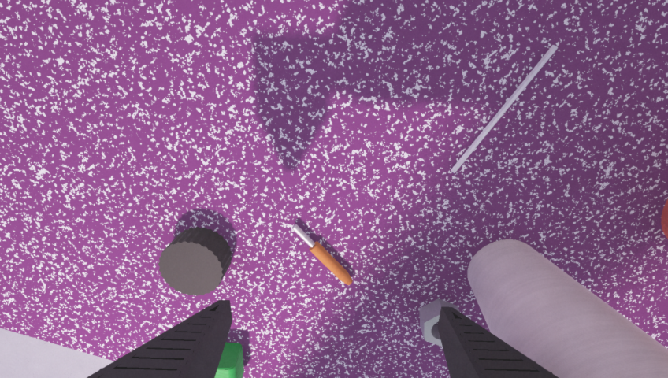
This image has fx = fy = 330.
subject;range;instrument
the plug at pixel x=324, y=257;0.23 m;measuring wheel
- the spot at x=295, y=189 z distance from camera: 0.22 m
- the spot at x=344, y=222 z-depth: 0.23 m
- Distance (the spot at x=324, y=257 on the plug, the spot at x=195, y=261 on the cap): 0.09 m
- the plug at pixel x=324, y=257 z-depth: 0.23 m
